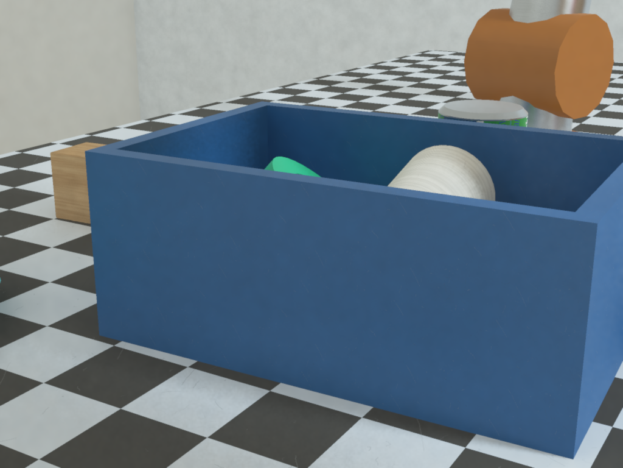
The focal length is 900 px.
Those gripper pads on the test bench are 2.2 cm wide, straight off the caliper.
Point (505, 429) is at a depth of 45 cm.
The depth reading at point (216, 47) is 386 cm.
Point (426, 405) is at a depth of 47 cm.
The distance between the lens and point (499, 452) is 44 cm.
